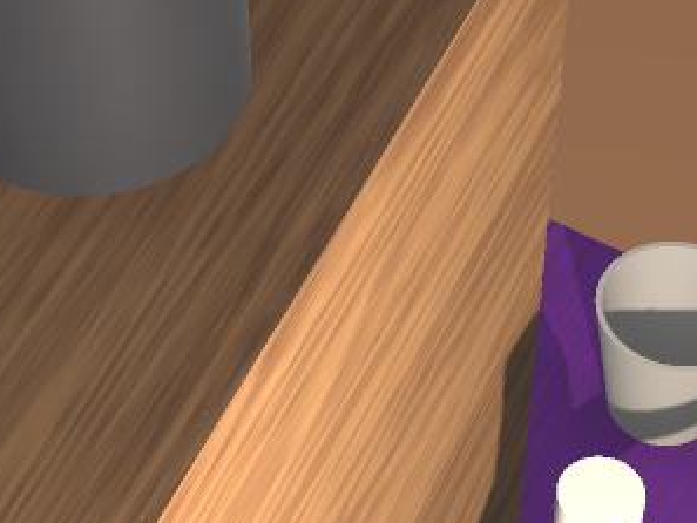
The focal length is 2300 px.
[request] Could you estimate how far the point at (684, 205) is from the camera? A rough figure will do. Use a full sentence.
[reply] The camera sees the point at (684, 205) at a depth of 2.04 meters.
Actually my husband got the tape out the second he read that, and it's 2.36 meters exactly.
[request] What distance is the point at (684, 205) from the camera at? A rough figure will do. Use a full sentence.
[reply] Seen from the camera, the point at (684, 205) lies at a depth of 2.36 meters.
